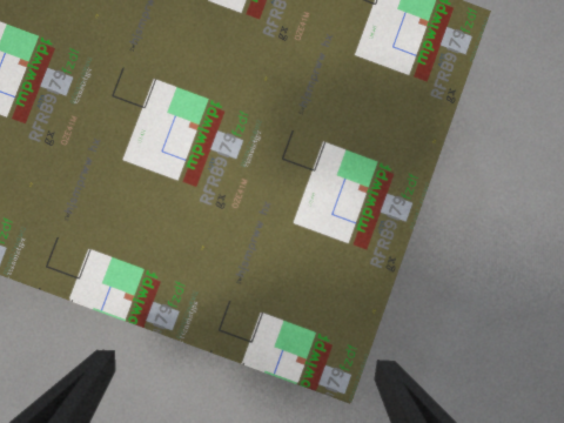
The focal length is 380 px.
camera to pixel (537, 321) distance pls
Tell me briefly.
About 15.4 cm.

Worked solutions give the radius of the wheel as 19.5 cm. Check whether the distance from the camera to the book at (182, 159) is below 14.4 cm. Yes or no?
yes

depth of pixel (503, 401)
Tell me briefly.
About 15.3 cm.

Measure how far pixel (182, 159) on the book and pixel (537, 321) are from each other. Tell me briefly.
That's roughly 14.9 cm.

